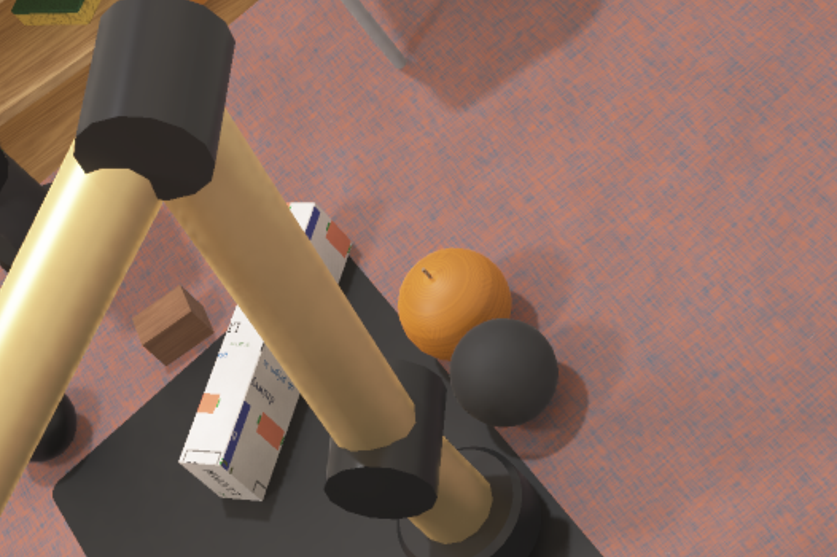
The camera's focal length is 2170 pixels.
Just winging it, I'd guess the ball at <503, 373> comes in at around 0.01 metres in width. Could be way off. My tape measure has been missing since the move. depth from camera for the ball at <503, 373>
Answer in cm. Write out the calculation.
Actual span ≈ 6.4 cm
Edge pixels: (451, 372), (557, 372)
Apparent span = 557 − 451 = 106 px
Distance = focal length × actual span ÷ apparent span = 2170 × 6.4 ÷ 106 = 131.0 cm
